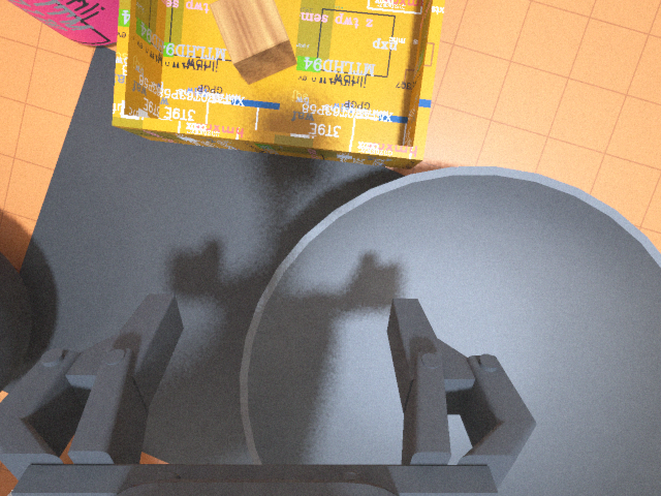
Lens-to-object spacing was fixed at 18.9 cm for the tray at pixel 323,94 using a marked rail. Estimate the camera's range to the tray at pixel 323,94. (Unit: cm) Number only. 18.9
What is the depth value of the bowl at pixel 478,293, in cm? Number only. 19.3
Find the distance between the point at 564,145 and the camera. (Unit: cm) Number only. 18.9
